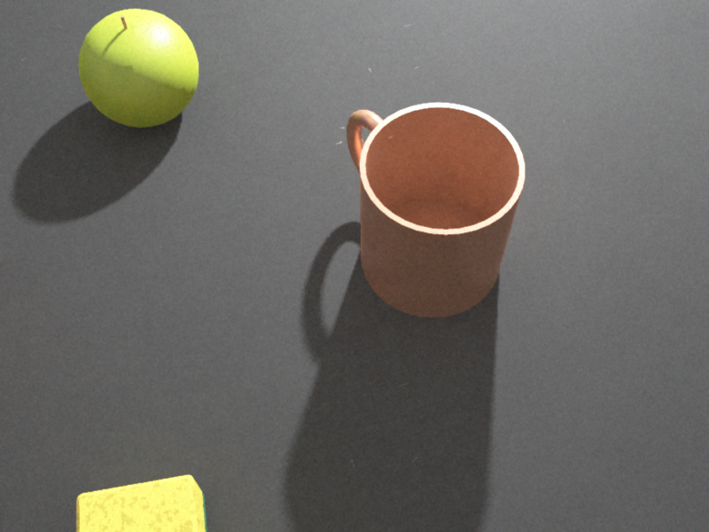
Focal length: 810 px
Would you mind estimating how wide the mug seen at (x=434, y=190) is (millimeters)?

89

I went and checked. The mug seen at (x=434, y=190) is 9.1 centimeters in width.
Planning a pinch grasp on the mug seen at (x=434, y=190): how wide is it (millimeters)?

91

